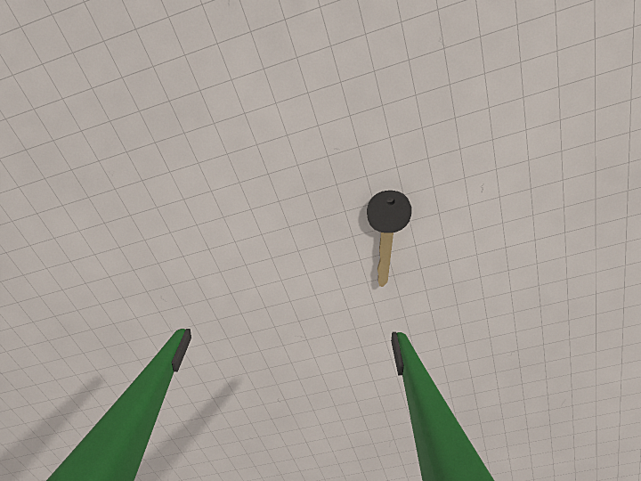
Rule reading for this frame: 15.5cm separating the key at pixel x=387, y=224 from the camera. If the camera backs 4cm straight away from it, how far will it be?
Going by the figure you gave, it's 19.5cm.
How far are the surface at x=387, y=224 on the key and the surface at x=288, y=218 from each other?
It comes to 3.6cm.
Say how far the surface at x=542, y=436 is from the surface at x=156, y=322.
It comes to 19.5cm.
